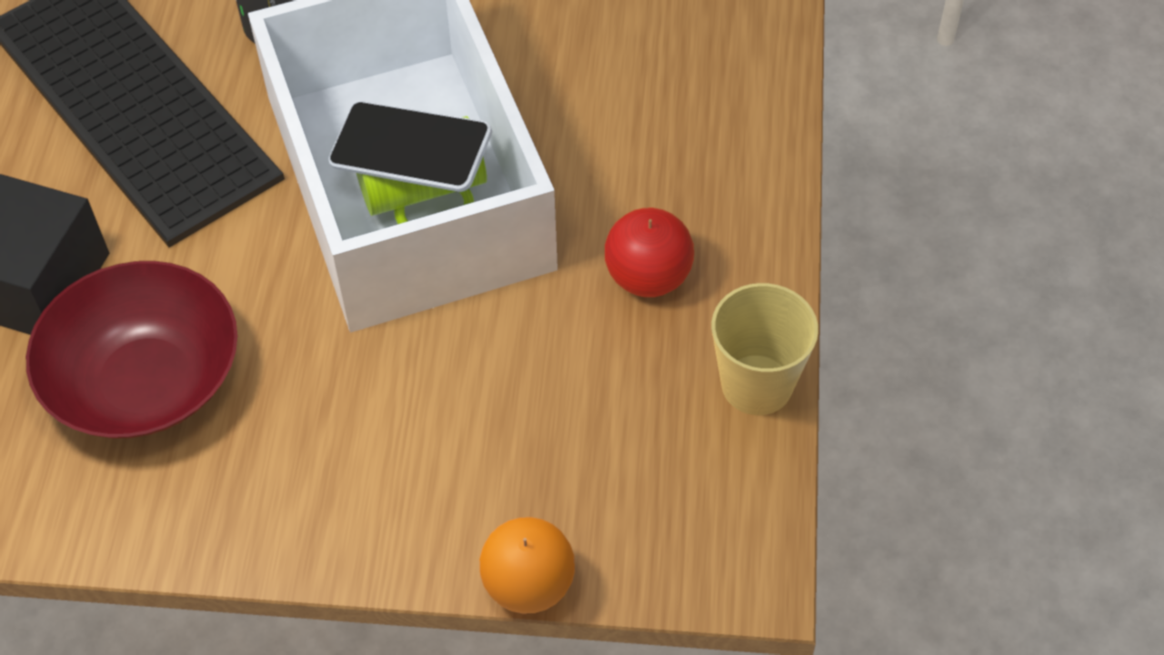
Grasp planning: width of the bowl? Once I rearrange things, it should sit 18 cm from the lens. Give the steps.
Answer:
Depth ≈ 153.3 cm
Edges: (29, 384), (234, 315)
Size in pixels = √((234 − 29)² + (384 − 315)²) = 216 px
Focal length ≈ 1750 px
Actual size = depth × size in pixels / focal length = 153.3 × 216 / 1750 = 18.9 cm
